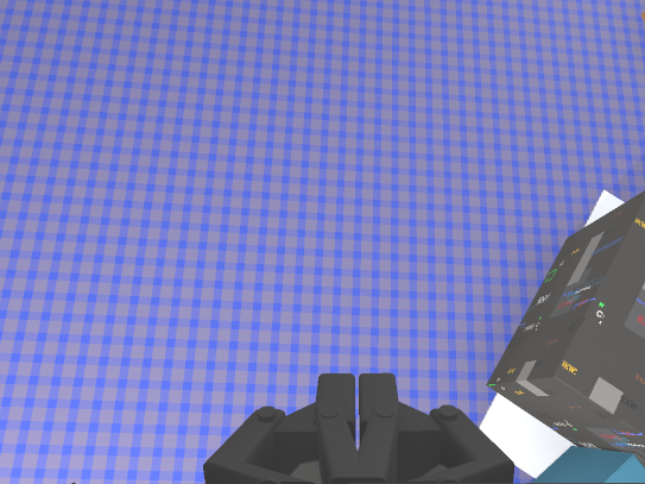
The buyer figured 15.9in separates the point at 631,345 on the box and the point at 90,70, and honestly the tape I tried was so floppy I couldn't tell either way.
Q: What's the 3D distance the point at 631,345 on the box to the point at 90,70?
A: About 15.1in.
